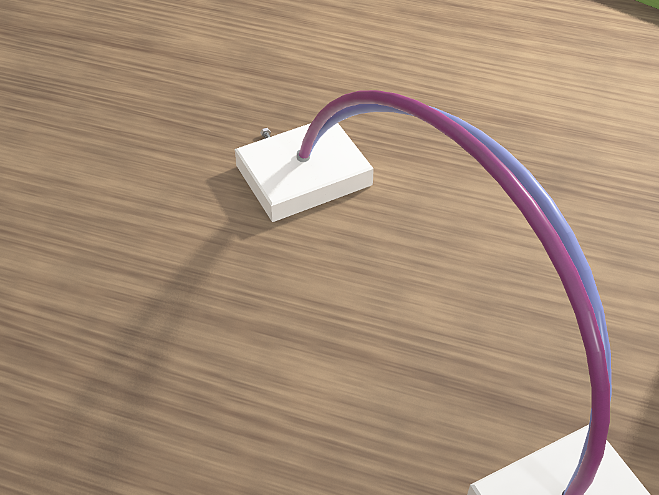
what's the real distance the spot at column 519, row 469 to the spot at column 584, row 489 2.2 inches
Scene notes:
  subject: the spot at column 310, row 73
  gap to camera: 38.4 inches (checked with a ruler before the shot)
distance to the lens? 38.4 inches
